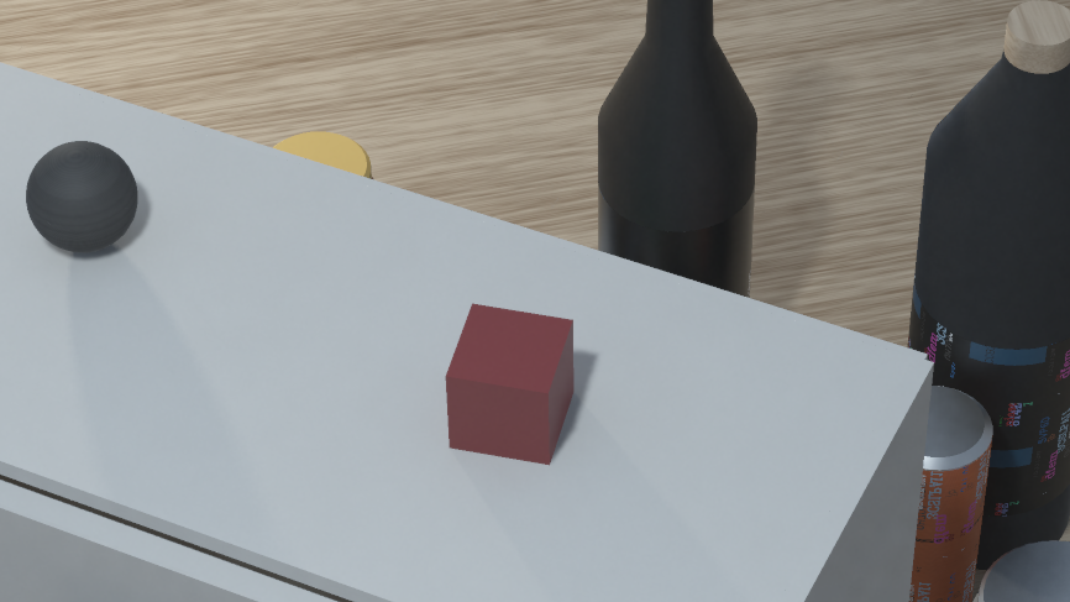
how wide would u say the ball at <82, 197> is Just about 41 mm.
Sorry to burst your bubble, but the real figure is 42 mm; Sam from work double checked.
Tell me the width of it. It's 42 mm, as stated.
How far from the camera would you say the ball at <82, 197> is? The camera is 1256 mm from the ball at <82, 197>.
